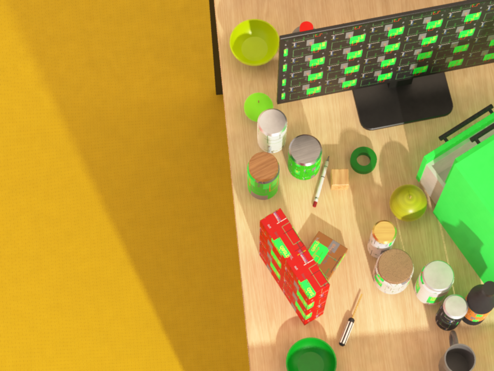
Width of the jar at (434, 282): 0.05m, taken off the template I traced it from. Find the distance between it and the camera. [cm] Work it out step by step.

Actual span = 5.0 cm (as stated)
Edges: (419, 275), (449, 290)
Span in pixels = √((449 − 419)² + (290 − 275)²) = 34 px
Focal length ≈ 1330 px
Depth = focal length × actual span / span in pixels = 1330 × 5.0 / 34 = 195.6 cm
